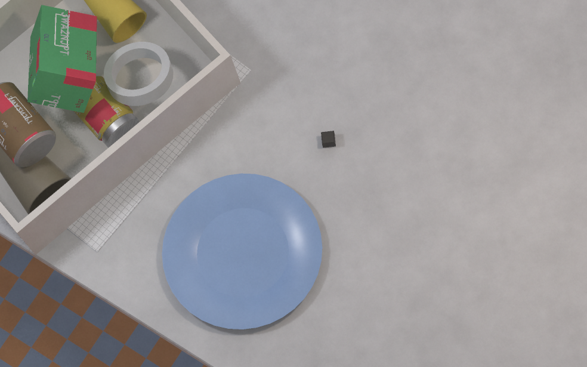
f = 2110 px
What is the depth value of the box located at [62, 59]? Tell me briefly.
Its depth is about 10 ft.
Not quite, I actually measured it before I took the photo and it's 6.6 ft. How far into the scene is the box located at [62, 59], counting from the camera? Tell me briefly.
It's 6.6 ft, as stated.
